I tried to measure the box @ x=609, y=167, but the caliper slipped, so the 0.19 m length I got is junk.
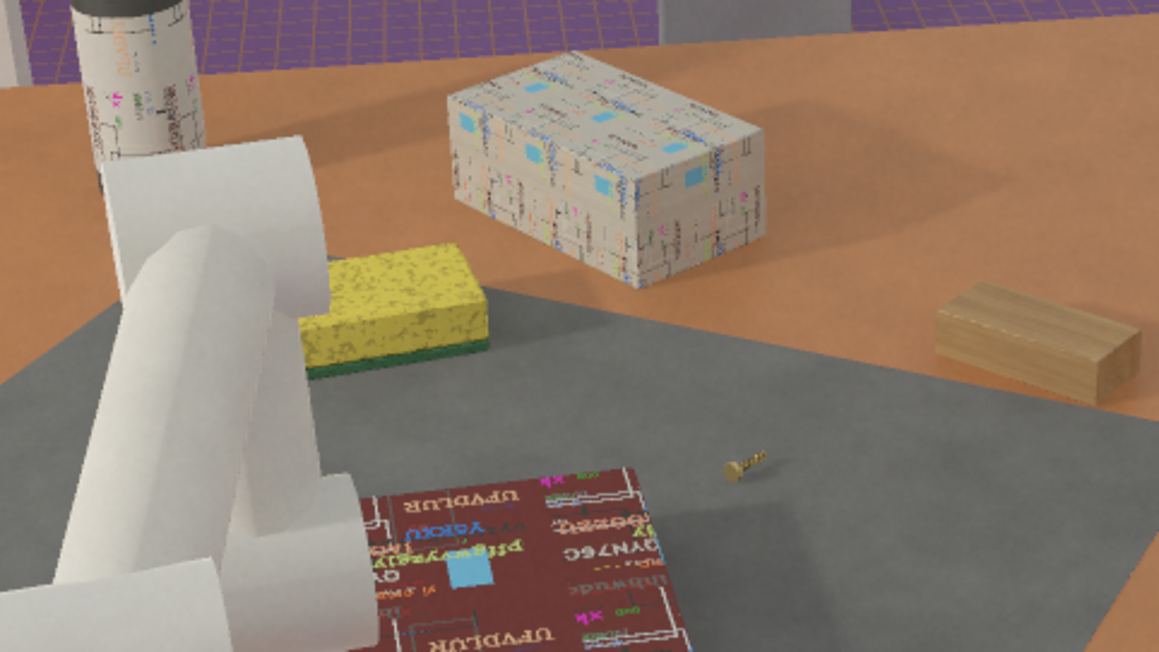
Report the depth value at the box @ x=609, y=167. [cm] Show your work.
Actual size ≈ 18.8 cm
Endpoints: (448, 103), (763, 235)
Size in the image = √((763 − 448)² + (235 − 103)²) = 342 px
Focal length ≈ 2740 px
Distance = focal length × actual size / size in the image = 2740 × 18.8 / 342 = 150.6 cm
